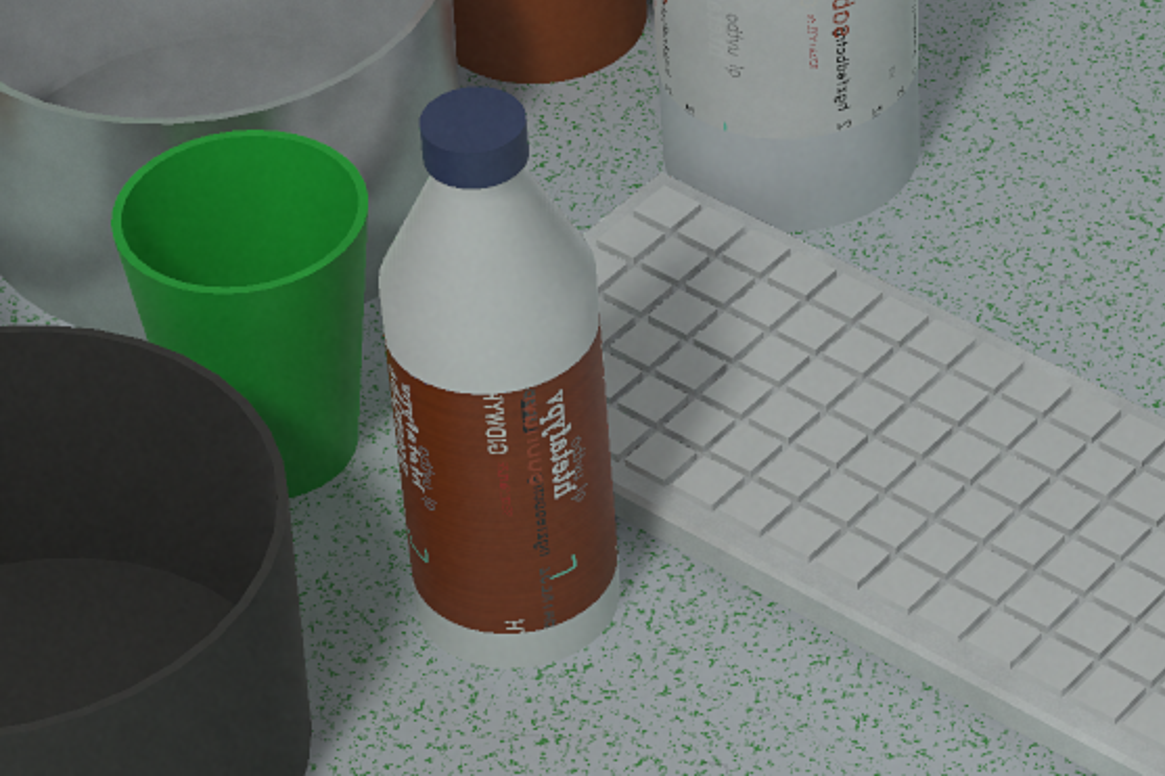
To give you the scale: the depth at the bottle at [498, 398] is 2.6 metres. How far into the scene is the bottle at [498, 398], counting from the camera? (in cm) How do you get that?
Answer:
Depth ≈ 260.0 cm (as stated)
So the depth is 260.0 cm.
